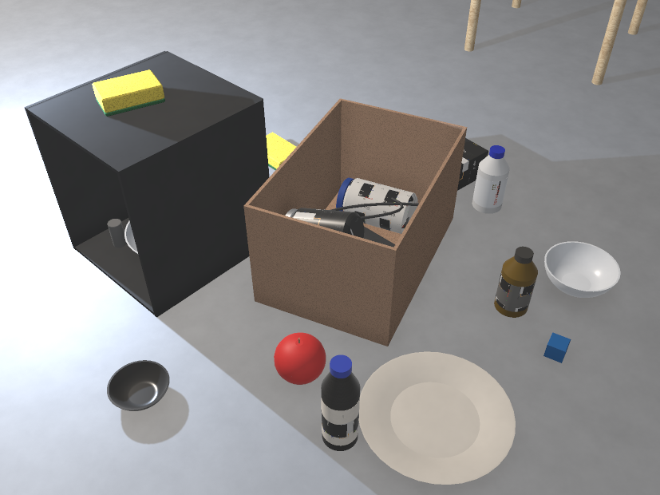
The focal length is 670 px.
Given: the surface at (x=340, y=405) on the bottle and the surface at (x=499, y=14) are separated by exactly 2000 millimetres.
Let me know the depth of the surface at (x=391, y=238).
1599 millimetres
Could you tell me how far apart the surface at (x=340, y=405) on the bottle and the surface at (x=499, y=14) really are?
2000 millimetres
